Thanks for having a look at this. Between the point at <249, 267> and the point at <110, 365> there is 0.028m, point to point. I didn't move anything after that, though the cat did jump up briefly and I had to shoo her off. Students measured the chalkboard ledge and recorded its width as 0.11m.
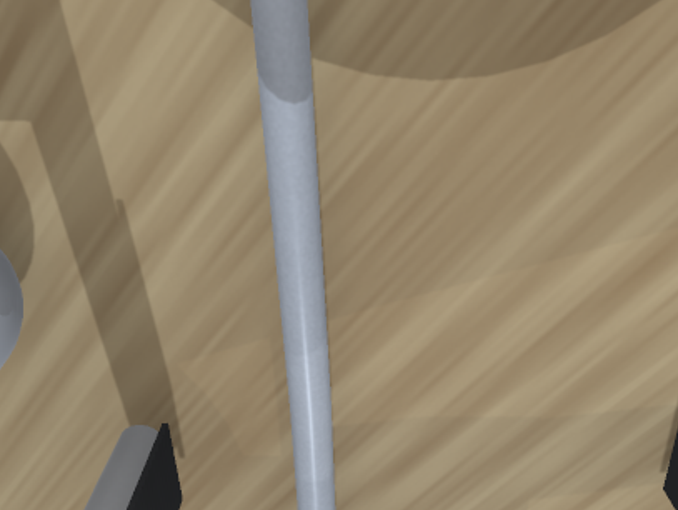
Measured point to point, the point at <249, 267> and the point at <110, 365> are 0.028m apart.
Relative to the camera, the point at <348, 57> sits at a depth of 0.075m.
